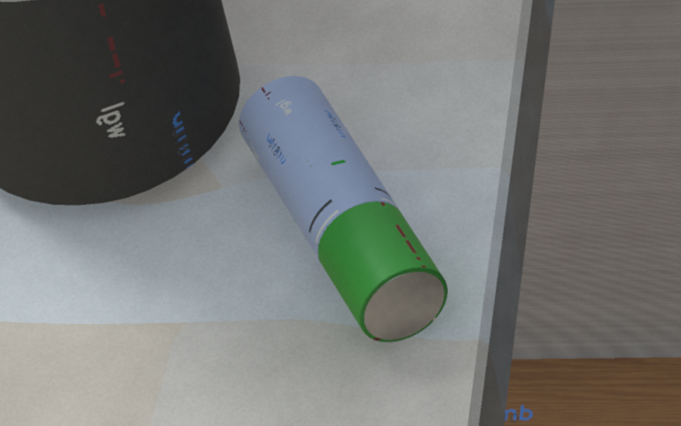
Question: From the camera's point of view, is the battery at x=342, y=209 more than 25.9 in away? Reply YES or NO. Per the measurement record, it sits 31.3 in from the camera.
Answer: YES.

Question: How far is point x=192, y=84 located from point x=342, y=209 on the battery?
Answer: 2 in.

